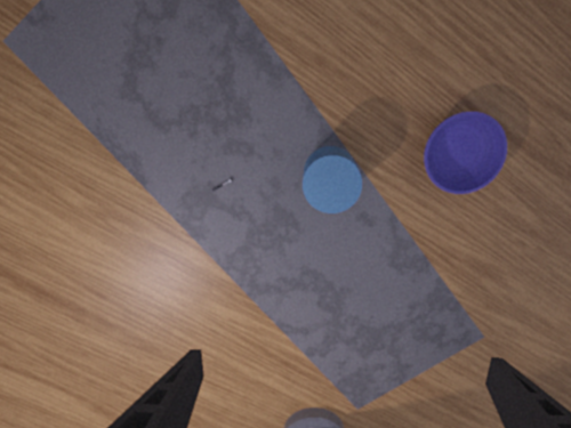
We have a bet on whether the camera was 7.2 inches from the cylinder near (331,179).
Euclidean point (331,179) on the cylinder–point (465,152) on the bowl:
6.2 inches
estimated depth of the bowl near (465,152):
15.8 inches
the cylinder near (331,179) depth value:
14.6 inches
